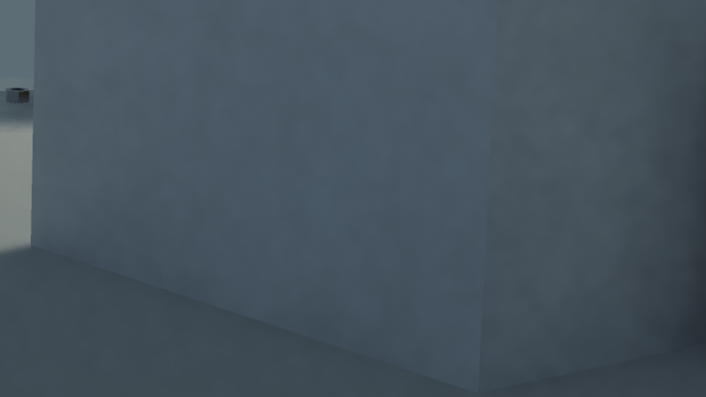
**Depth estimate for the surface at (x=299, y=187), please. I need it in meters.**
1.66 m

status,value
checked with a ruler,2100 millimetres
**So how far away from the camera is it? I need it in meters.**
2.1 m

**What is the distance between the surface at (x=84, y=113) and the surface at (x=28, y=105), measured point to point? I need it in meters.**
2.1 m

